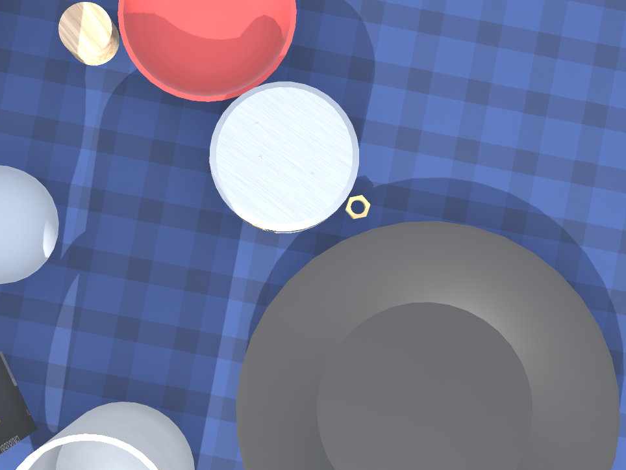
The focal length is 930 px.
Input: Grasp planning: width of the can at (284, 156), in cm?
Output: ~8.4 centimetres
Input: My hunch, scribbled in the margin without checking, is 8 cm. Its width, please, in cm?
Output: ~8.4 centimetres
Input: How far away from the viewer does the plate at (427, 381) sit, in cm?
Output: ~54.9 centimetres
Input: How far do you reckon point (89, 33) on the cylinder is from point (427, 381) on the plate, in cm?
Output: ~28.3 centimetres
